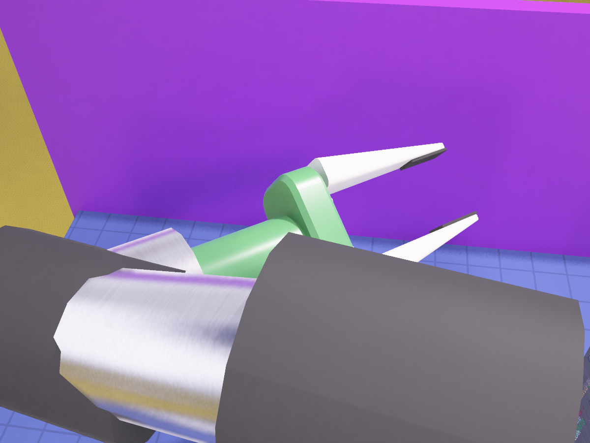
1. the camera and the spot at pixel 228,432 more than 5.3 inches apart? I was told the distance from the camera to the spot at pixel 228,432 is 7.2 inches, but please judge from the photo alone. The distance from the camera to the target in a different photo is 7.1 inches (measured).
yes
